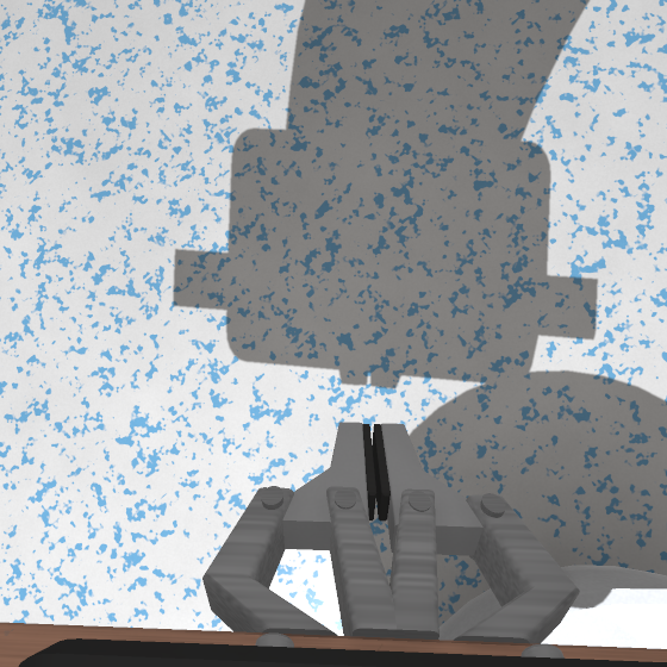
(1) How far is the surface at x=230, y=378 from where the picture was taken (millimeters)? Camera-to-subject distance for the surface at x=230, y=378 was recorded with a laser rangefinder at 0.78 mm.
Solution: It looks closer to 119 mm, so I'd double-check that 0.78 mm.
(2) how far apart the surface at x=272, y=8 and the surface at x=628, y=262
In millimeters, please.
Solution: About 153 mm
